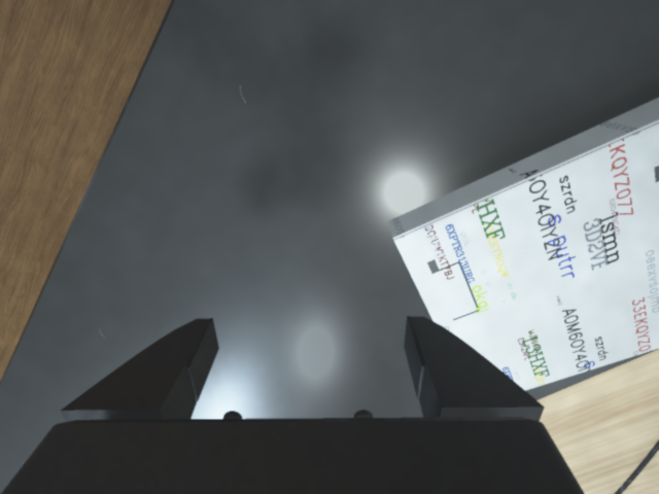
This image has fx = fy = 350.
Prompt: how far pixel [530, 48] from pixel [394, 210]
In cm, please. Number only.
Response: 9.4

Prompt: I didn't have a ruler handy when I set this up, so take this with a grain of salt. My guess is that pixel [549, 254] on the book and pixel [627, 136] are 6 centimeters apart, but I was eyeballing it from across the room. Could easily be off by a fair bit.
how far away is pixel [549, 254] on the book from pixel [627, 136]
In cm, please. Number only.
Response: 6.1

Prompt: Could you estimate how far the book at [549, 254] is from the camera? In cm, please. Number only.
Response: 18.1

